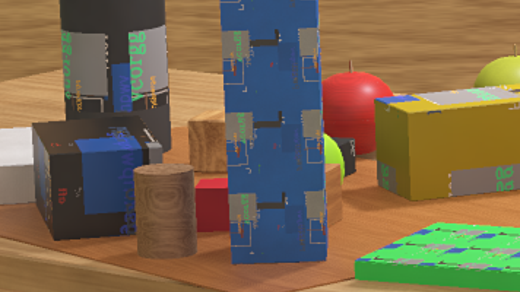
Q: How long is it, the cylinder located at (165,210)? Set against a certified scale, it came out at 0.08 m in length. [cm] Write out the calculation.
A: Real span ≈ 8.0 cm (your figure)
No estimate is needed, so the answer is 8.0 cm.
